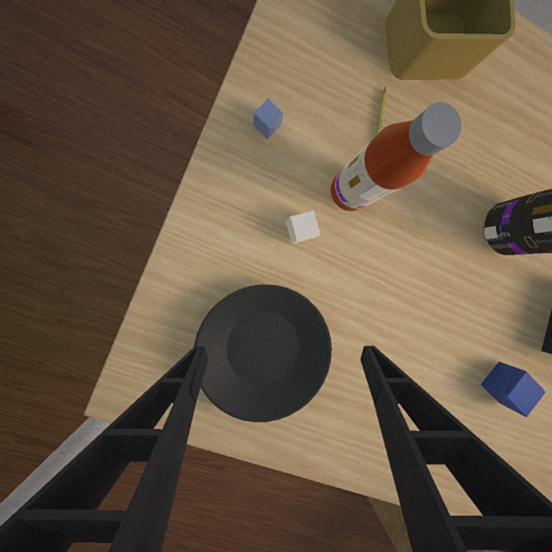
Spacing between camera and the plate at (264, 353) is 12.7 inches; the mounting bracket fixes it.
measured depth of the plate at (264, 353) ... 12.7 inches
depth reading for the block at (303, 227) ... 11.7 inches
